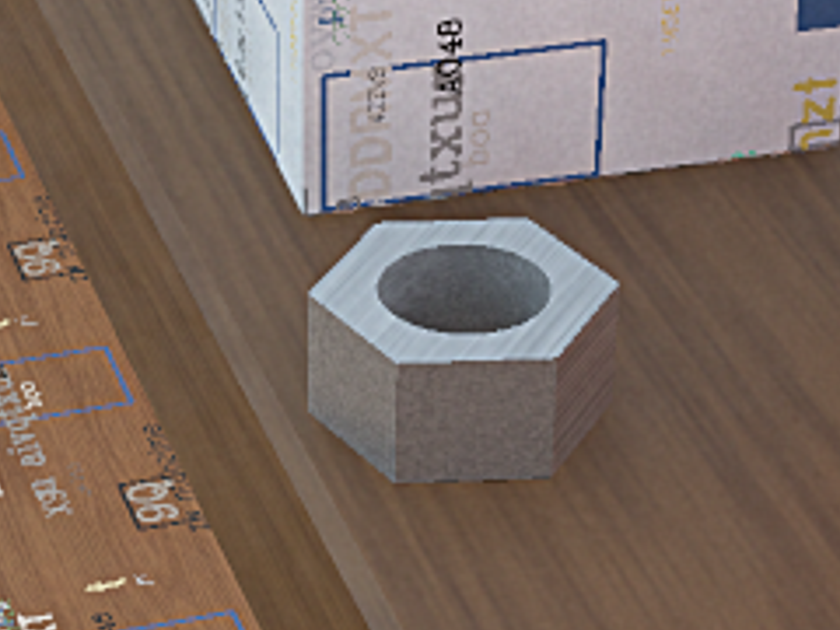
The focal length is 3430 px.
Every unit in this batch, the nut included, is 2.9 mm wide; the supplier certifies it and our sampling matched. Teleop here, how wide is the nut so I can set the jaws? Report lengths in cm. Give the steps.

2.9 mm can't be right, so I'll go by the picture.
Distance from the camera ≈ 32.7 cm
Endpoints: (309, 350), (614, 350)
Span in the image = 614 - 309 = 305 px
True span = distance from the camera * span in the image / focal length = 32.7 * 305 / 3430 = 2.9 cm
